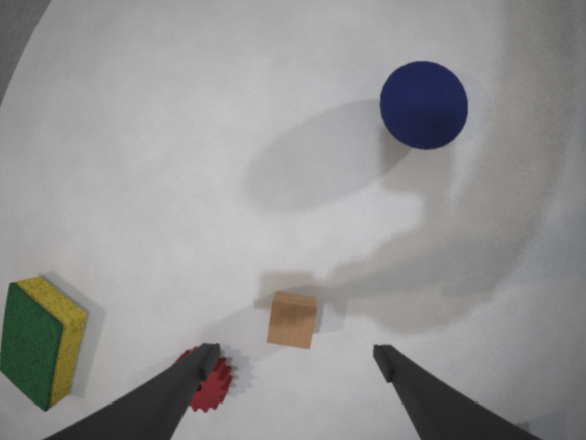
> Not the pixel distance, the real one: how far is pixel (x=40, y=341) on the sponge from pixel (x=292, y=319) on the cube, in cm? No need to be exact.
19 cm
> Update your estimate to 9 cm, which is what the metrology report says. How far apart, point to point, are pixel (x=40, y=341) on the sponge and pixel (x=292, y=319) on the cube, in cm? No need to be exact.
9 cm
